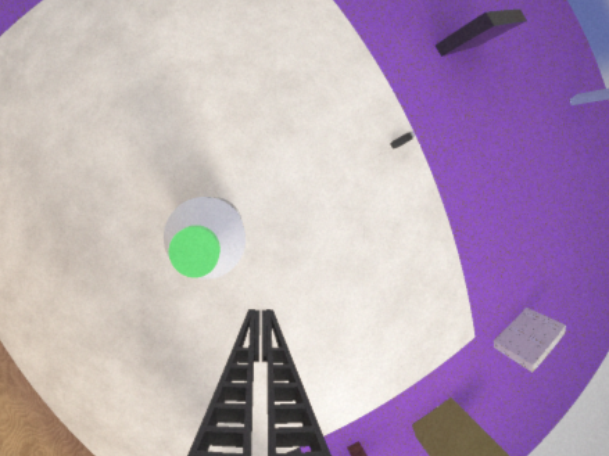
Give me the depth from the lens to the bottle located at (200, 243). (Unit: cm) ~15.7 centimetres
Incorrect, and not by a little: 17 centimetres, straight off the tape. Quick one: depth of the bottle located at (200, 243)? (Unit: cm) 17 centimetres
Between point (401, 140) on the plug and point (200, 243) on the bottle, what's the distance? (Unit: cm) ~34.7 centimetres
